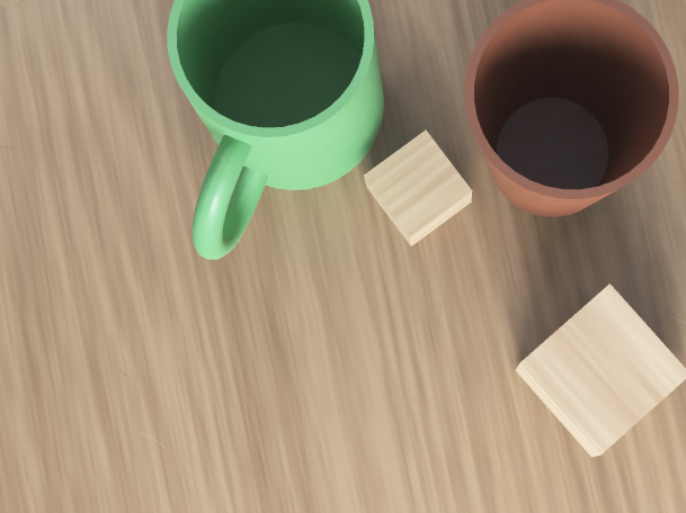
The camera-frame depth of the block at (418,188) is 70 cm.
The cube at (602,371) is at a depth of 68 cm.
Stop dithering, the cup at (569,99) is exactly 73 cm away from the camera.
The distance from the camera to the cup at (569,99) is 73 cm.
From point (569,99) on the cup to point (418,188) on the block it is 7 cm.
